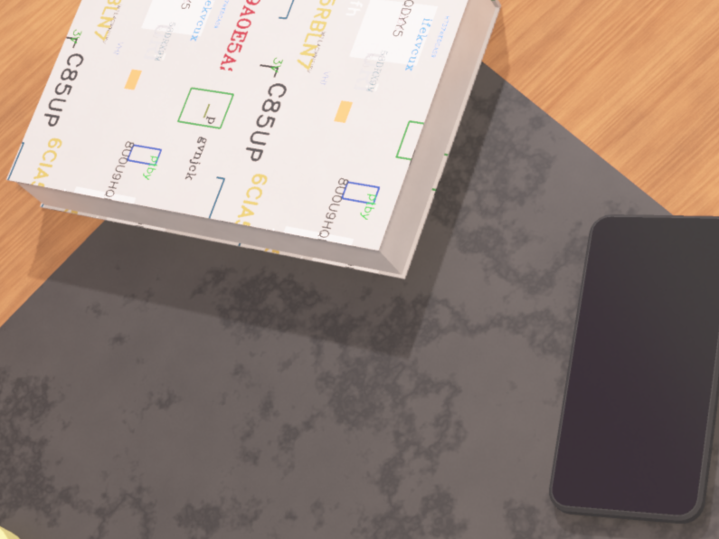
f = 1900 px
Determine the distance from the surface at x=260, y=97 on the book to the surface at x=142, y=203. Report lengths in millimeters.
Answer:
81 millimetres
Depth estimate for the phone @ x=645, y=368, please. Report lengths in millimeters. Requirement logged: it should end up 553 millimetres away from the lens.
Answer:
856 millimetres
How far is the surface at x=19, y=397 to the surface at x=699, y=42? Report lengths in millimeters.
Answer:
391 millimetres
